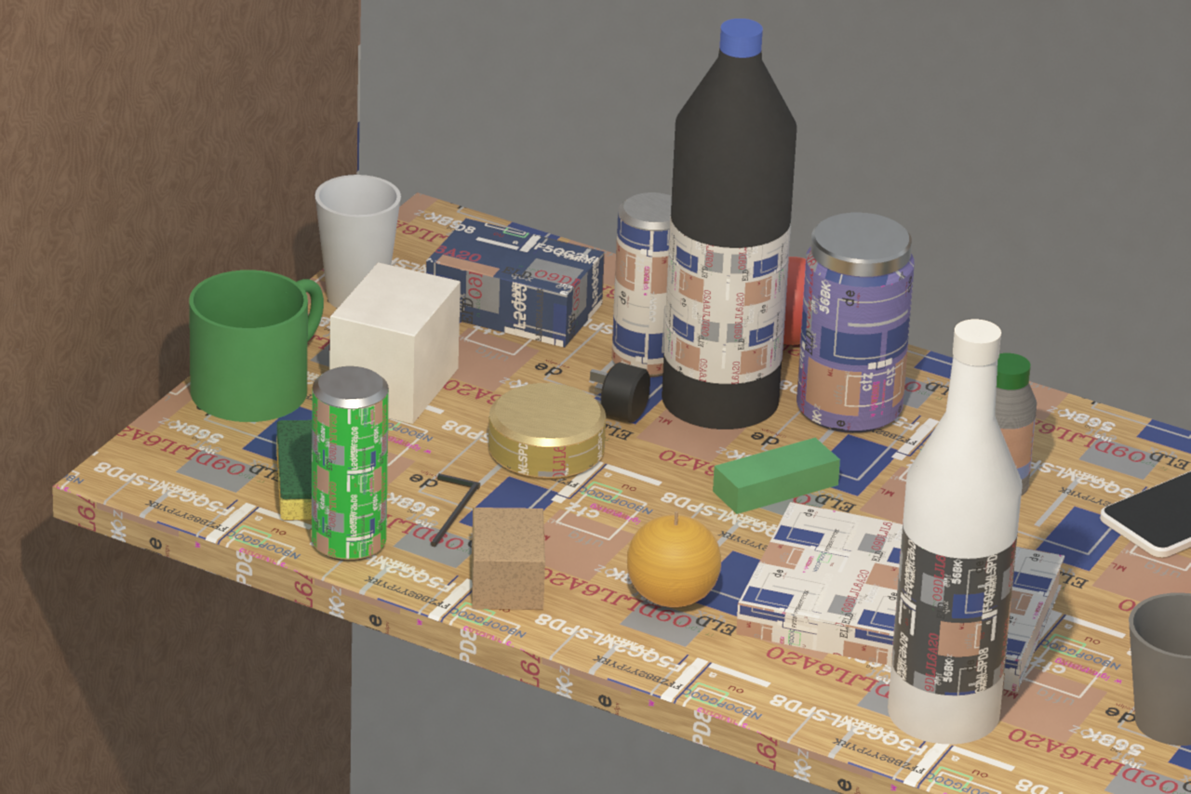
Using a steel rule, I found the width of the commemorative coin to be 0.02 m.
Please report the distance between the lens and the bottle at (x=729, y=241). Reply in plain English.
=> Its depth is about 3.5 m.
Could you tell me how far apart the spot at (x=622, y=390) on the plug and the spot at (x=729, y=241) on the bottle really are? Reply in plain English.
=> ~0.15 m
